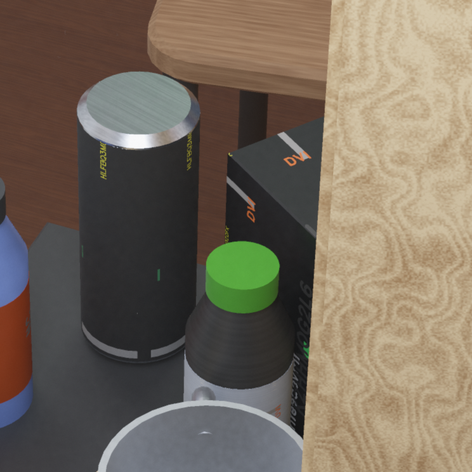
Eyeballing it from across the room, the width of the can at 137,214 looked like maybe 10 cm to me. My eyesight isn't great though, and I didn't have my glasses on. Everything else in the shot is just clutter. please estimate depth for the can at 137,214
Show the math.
Real size: about 5.2 cm
Endpoints: (78, 217), (197, 217)
Size in pixels = 197 - 78 = 119 px
Focal length: about 2420 px
Distance = focal length * real size / size in pixels = 2420 * 5.2 / 119 = 105.7 cm
